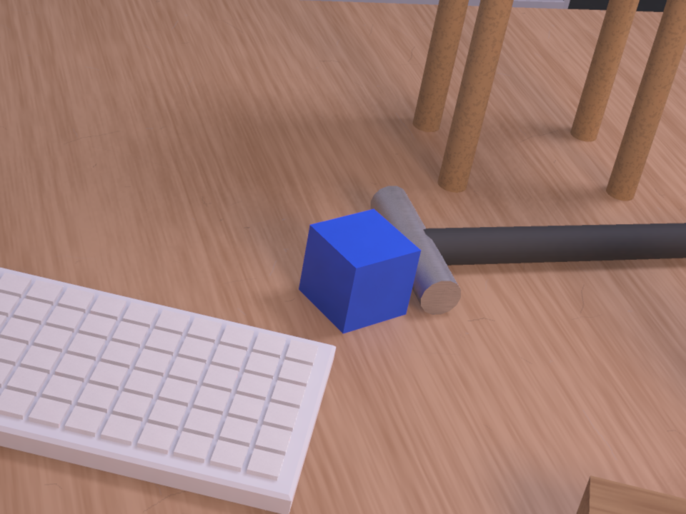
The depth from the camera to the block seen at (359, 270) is 75.1 cm.
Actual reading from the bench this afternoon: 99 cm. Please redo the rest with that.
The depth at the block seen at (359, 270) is 99 cm.
